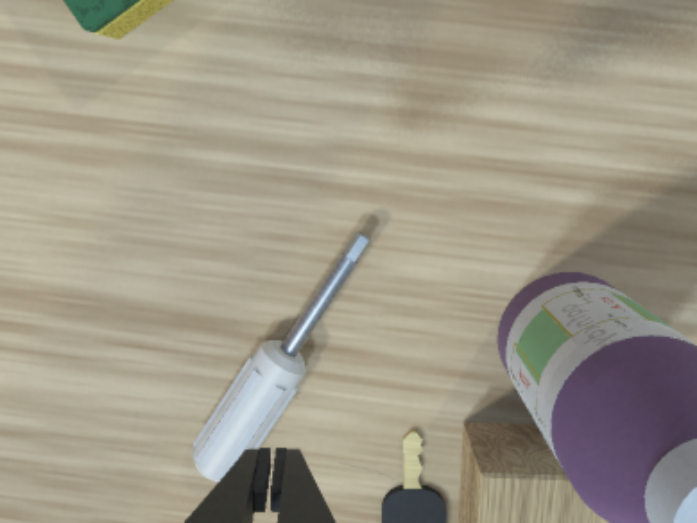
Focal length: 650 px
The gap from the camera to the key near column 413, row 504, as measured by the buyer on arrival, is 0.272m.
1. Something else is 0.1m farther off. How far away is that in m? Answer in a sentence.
Going by the figure you gave, it's 0.372m.
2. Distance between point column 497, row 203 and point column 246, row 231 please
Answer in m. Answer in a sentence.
It comes to 0.096m.
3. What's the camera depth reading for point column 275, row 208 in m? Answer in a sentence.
That's 0.247m.
